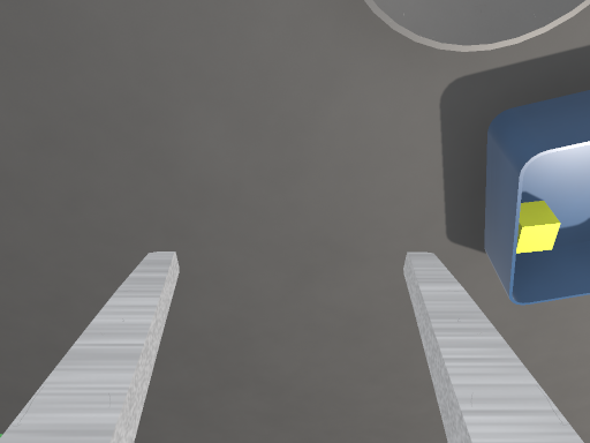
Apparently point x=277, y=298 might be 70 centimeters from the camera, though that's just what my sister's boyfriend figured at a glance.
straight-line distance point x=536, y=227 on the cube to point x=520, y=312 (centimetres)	13
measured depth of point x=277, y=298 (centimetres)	37
